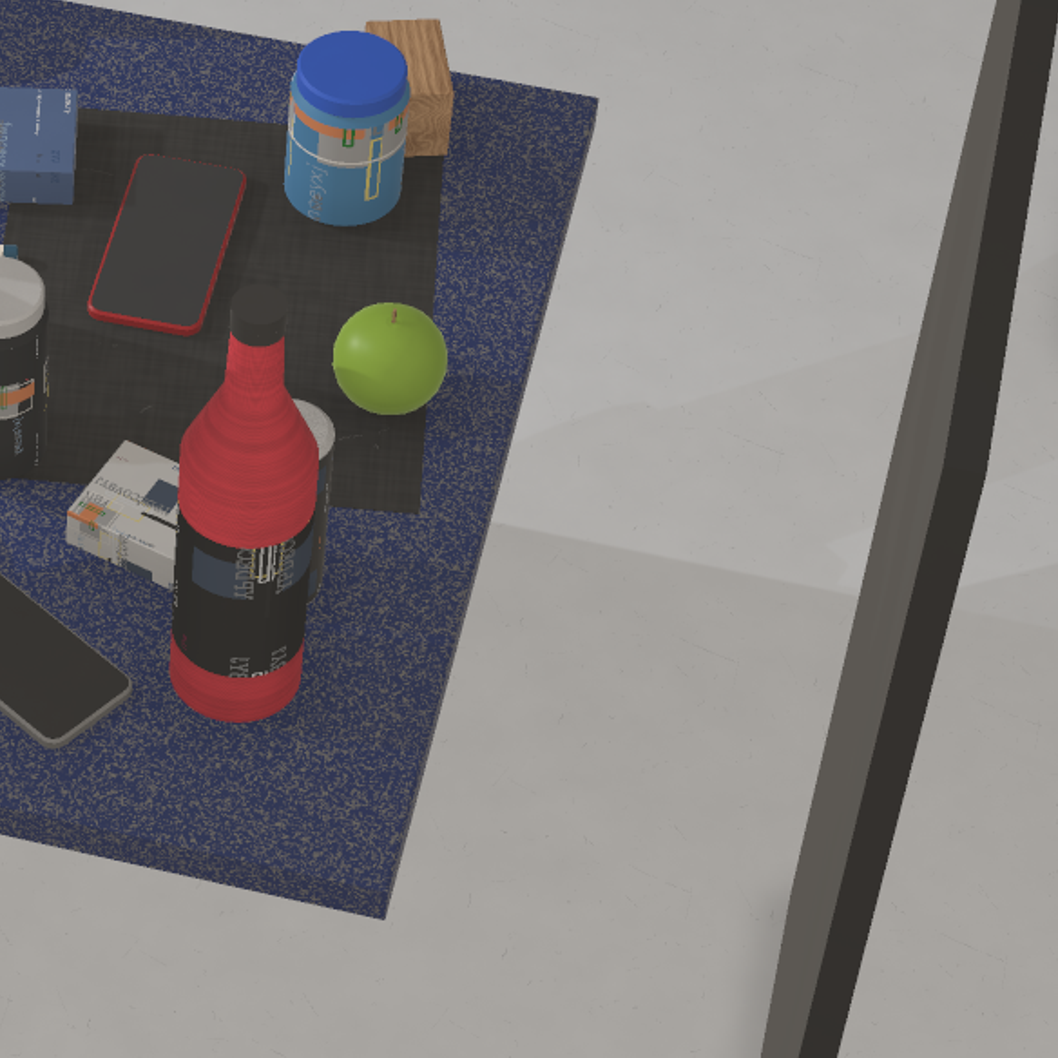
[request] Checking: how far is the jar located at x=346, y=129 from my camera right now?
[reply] Depth: 8.5 ft.
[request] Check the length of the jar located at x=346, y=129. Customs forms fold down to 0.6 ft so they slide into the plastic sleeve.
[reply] It's 0.4 ft long.
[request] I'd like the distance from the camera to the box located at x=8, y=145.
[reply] Maybe 8.8 ft.
